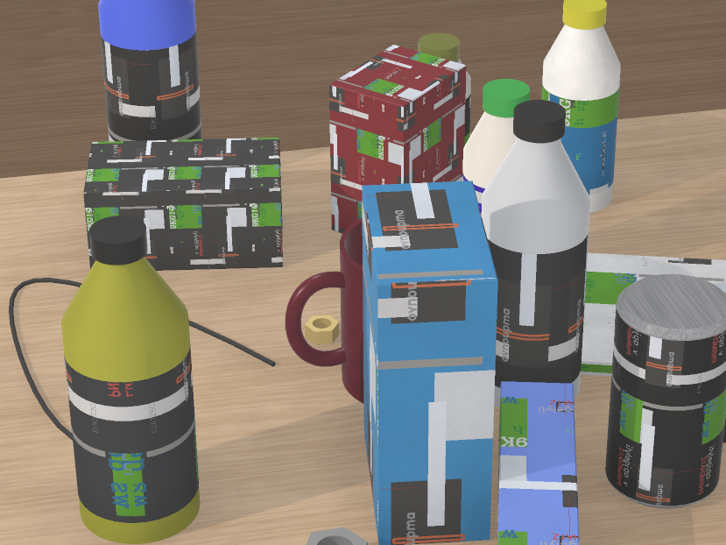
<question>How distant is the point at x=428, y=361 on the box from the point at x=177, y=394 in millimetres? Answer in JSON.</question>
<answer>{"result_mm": 140}</answer>
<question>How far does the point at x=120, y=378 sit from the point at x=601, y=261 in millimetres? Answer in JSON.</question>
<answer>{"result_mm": 423}</answer>
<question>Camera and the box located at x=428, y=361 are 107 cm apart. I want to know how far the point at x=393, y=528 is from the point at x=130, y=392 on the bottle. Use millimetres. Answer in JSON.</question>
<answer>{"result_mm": 167}</answer>
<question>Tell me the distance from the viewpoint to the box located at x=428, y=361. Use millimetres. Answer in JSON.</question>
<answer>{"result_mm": 1070}</answer>
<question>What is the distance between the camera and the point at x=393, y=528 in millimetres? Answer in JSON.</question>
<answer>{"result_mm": 1126}</answer>
